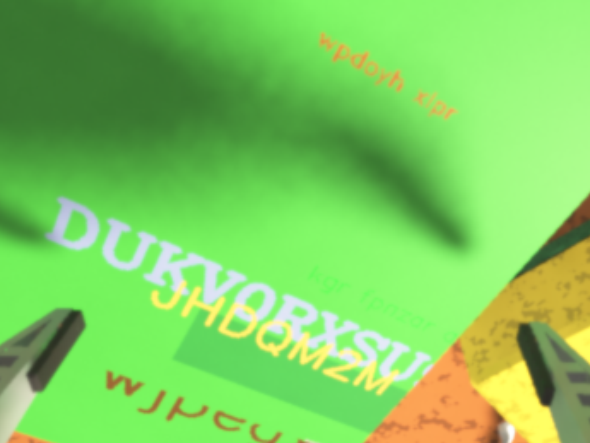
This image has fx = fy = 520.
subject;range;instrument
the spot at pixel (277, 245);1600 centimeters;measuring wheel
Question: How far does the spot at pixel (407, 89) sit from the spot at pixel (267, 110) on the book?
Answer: 2.9 centimeters

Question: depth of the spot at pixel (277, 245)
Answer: I think there's been a mix-up: it looks like 12.5 centimeters, not 1600 centimeters.

